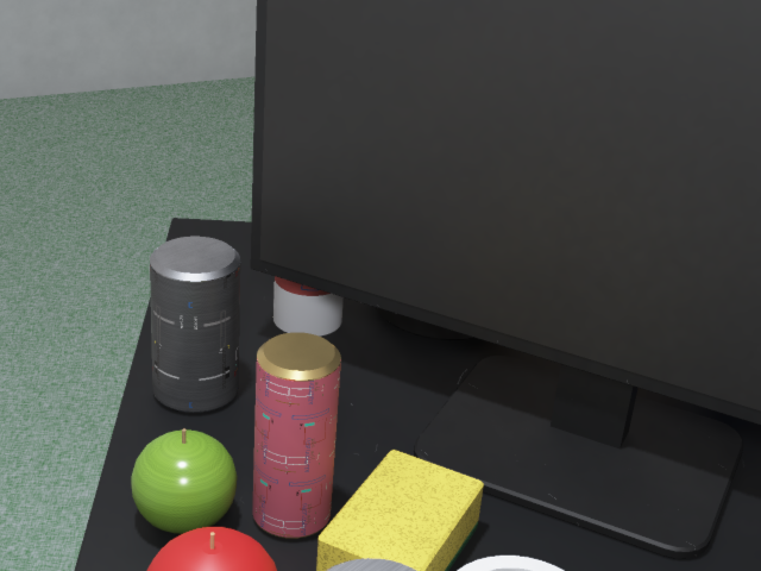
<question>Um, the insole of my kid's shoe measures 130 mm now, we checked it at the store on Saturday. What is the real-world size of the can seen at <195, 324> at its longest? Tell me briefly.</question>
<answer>Looks like 133 mm.</answer>
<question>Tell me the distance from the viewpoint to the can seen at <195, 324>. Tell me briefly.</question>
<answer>876 mm, roughly.</answer>
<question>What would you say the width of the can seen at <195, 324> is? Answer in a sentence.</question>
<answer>I'd put it at 64 mm.</answer>
